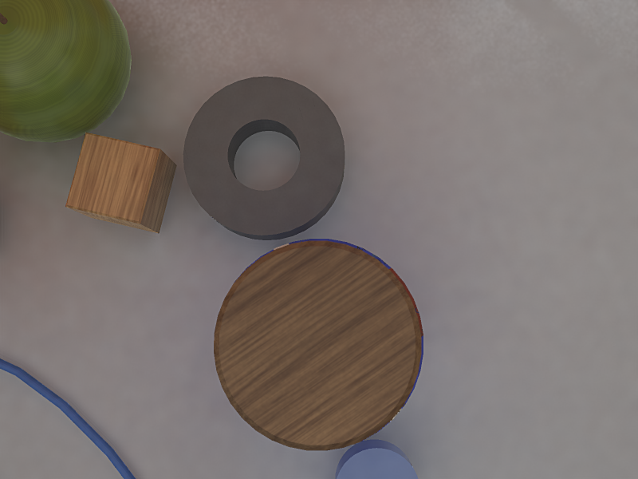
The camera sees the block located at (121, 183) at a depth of 29.8 cm.
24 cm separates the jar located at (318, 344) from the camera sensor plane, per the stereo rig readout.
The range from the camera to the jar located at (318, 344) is 24 cm.
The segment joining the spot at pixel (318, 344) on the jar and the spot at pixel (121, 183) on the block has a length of 13.9 cm.
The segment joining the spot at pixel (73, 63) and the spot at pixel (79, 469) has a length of 19.2 cm.
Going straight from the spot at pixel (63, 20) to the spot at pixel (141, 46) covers 7.3 cm.
